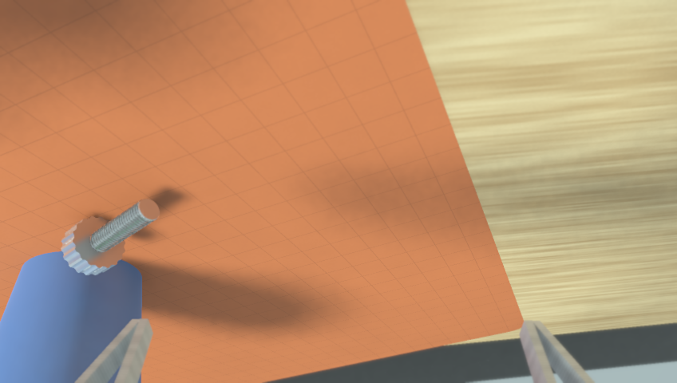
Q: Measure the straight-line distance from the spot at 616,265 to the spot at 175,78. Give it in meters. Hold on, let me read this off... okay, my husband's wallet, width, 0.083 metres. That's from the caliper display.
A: 0.238 metres
